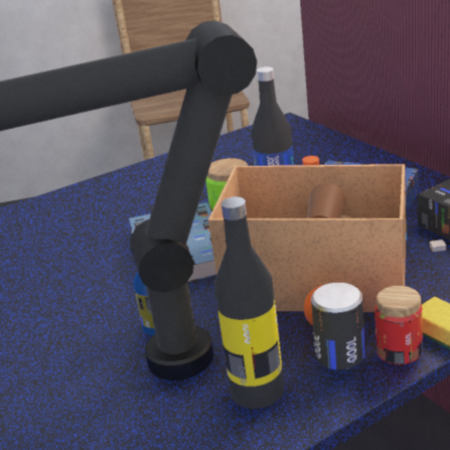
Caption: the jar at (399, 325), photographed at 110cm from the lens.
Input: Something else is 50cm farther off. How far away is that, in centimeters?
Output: That comes to 160cm.
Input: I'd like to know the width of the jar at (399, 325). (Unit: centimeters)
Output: 6.6cm
